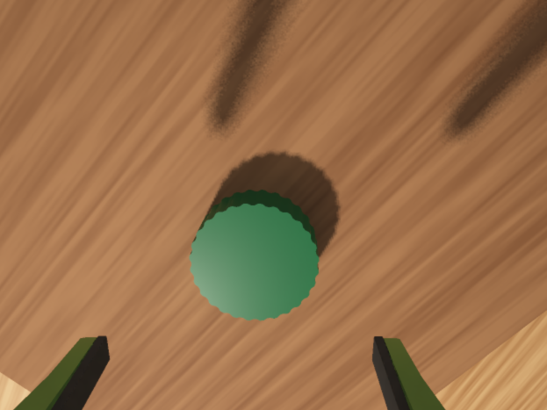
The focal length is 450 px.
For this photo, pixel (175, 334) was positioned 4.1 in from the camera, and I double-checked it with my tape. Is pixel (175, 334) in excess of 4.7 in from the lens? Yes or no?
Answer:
no
